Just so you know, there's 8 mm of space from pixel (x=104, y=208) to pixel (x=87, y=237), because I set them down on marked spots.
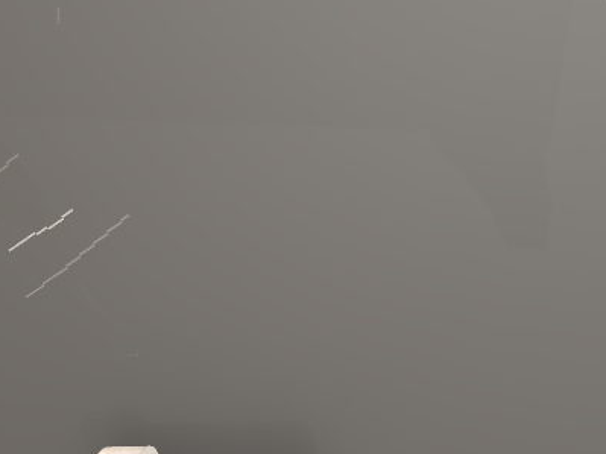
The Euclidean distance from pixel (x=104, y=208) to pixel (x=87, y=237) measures 8 mm.
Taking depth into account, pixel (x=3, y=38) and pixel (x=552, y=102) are 102 mm apart.
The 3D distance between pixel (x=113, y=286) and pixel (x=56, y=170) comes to 28 mm.
